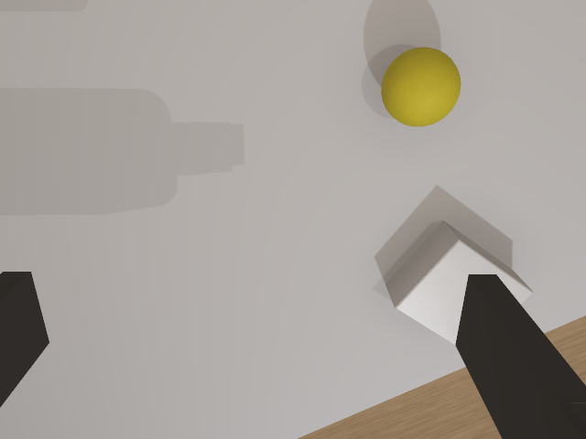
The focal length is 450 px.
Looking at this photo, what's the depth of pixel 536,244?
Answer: It's roughly 12.5 inches from the lens.
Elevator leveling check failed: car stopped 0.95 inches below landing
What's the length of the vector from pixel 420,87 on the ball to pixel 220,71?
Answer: approx 4.6 inches
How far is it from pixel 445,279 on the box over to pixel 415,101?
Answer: About 4.7 inches.
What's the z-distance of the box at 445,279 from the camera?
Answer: Around 11.5 inches.
